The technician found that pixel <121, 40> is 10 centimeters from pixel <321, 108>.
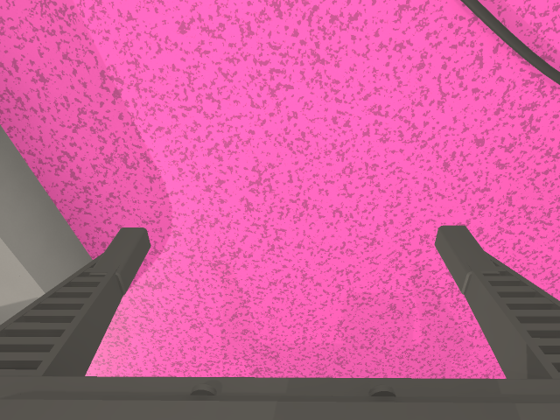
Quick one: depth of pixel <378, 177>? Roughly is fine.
20 centimeters.
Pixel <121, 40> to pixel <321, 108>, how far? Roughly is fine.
10 centimeters.
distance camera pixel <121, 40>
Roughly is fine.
17 centimeters.
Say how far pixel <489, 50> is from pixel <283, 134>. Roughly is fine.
10 centimeters.
